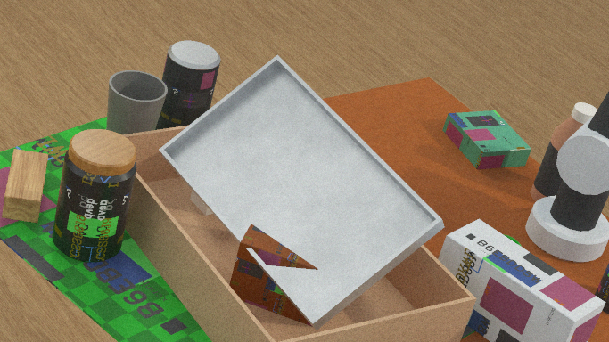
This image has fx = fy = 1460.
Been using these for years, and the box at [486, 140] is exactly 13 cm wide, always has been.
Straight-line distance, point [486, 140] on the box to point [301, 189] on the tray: 56 cm.
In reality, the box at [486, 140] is 13 cm wide.
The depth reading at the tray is 202 cm.
